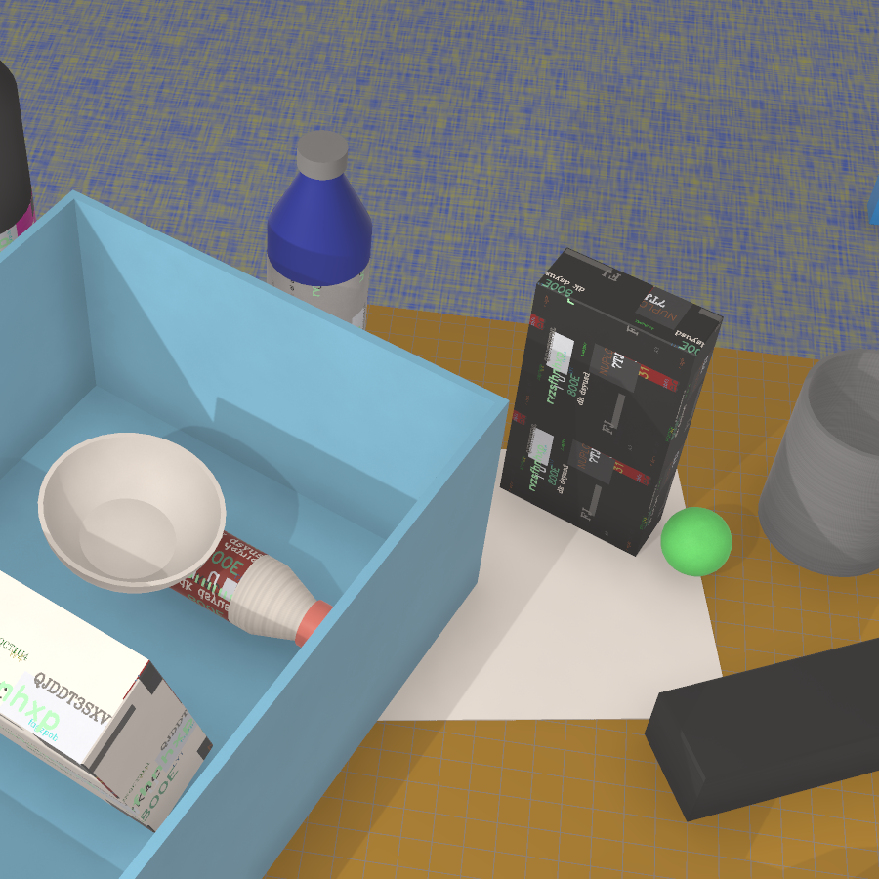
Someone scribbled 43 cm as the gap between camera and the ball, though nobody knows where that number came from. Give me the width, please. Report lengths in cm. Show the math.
Distance from the camera ≈ 98.0 cm
Edges: (660, 541), (731, 541)
Apparent size = 731 - 660 = 71 px
Focal length ≈ 1610 px
Physical size = distance from the camera * apparent size / focal length = 98.0 * 71 / 1610 = 4.3 cm
